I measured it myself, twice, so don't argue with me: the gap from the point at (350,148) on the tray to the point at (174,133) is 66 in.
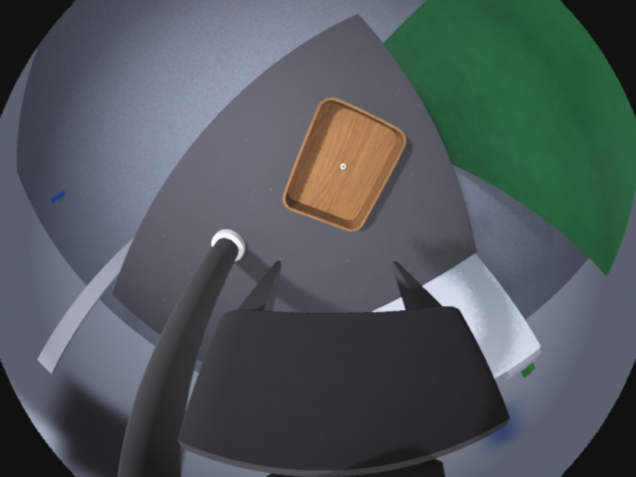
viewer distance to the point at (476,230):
71 in.
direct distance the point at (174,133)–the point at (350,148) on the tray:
66 in.
